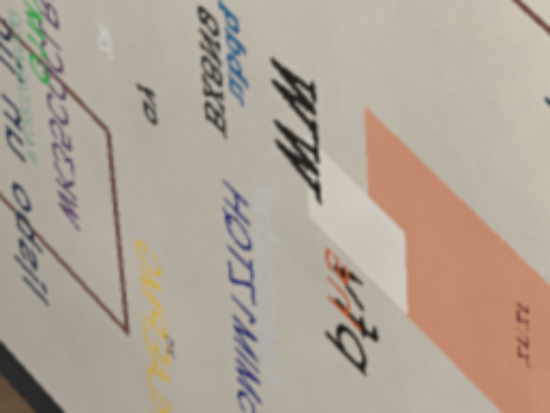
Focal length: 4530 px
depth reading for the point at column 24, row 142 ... 0.72 meters.
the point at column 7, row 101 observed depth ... 0.72 meters.
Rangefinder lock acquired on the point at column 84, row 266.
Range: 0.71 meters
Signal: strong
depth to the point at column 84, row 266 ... 0.71 meters.
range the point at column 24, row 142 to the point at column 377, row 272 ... 0.11 meters.
